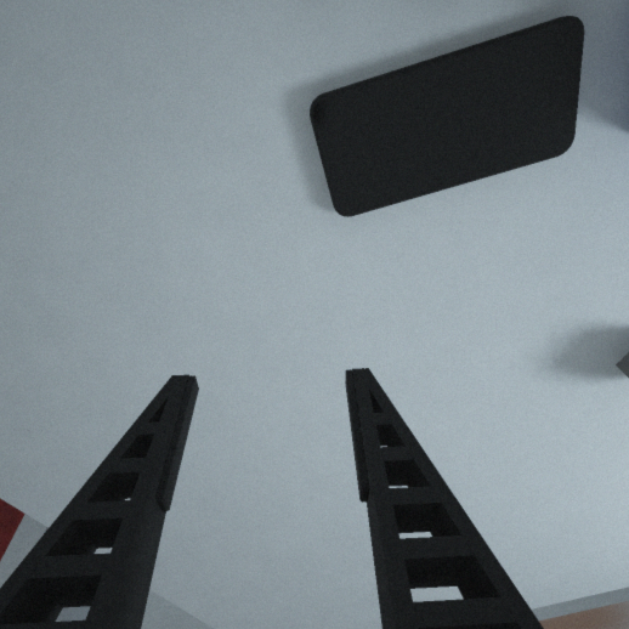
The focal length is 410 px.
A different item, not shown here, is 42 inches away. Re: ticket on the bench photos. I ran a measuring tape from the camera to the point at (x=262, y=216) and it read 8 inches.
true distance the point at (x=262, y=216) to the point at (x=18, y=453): 9.8 inches
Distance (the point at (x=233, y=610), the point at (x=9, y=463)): 12.5 inches
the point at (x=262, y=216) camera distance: 8 inches
